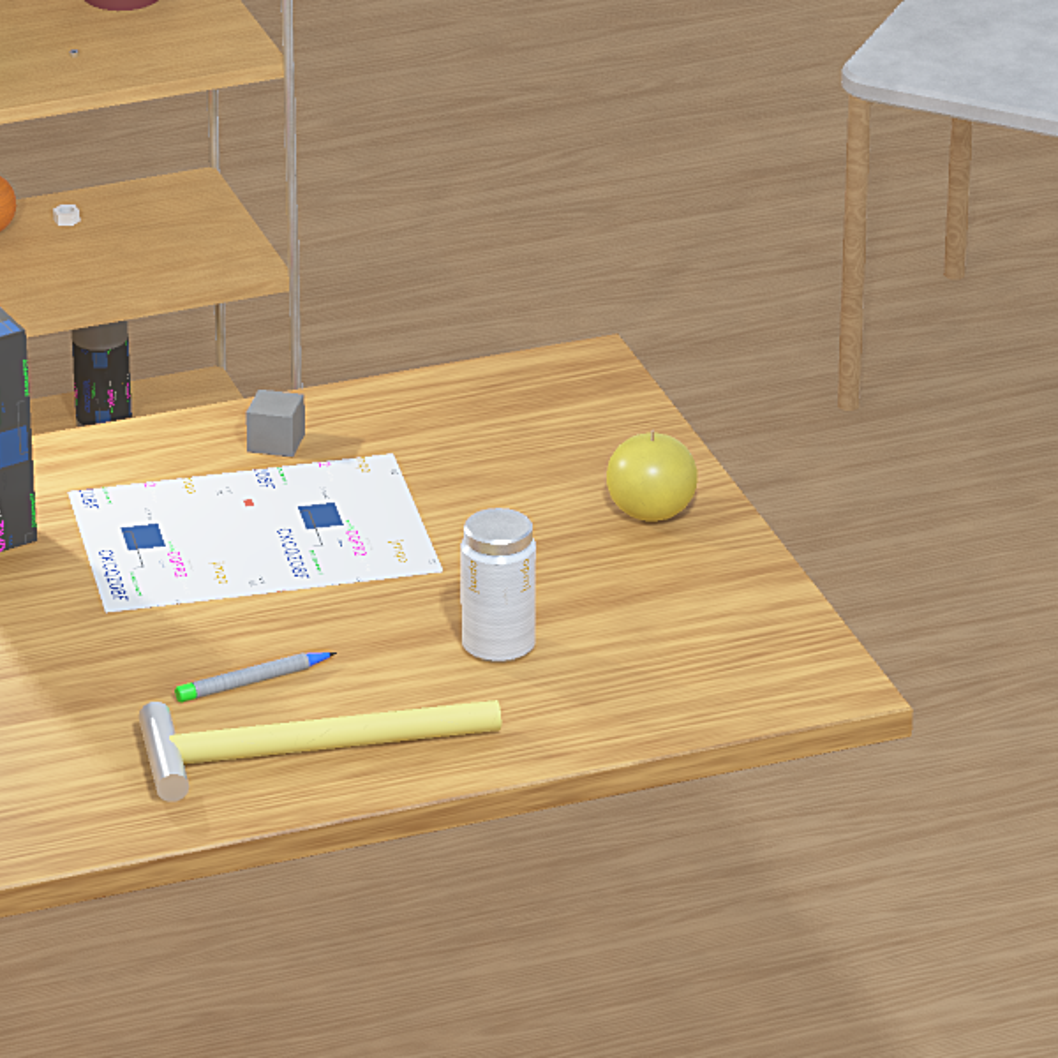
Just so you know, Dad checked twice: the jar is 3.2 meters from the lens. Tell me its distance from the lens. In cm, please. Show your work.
Depth: about 320.0 cm (as stated)
There's nothing to calculate: the depth is 320.0 cm.
